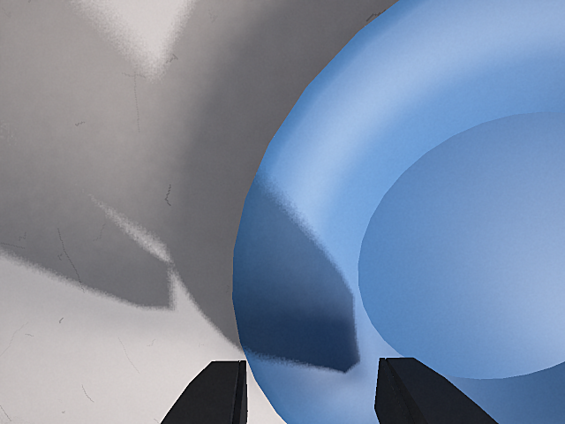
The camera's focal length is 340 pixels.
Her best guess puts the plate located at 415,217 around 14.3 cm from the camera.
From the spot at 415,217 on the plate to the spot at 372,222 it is 1.1 cm.
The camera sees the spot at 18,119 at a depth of 8.6 cm.
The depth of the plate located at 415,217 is 8.6 cm.
